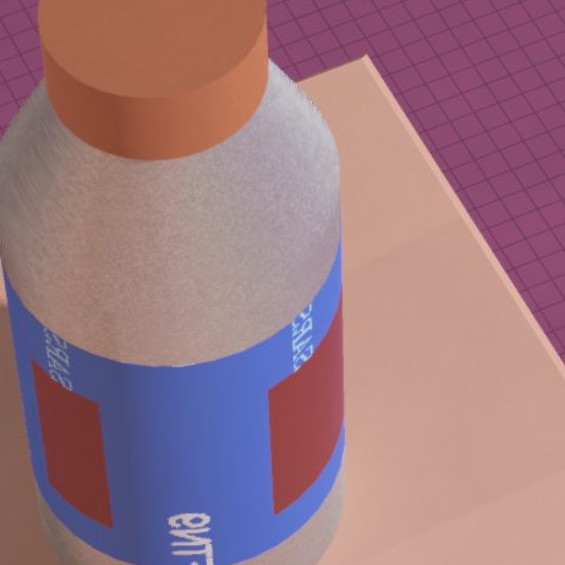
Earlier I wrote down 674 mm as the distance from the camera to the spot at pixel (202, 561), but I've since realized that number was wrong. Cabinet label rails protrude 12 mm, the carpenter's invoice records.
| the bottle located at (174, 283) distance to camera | 454 mm |
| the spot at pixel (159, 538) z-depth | 502 mm |
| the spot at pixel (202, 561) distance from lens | 507 mm |
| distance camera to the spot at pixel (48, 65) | 442 mm |
